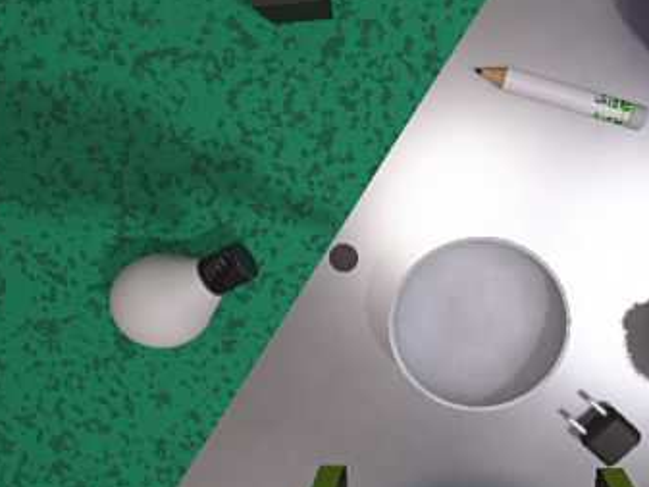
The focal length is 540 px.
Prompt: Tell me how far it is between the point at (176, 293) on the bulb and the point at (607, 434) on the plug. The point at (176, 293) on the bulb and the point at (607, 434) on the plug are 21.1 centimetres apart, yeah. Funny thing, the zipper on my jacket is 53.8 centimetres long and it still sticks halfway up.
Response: 21.1 centimetres

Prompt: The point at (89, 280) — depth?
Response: 29.9 centimetres

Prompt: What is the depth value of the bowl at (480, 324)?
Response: 25.5 centimetres

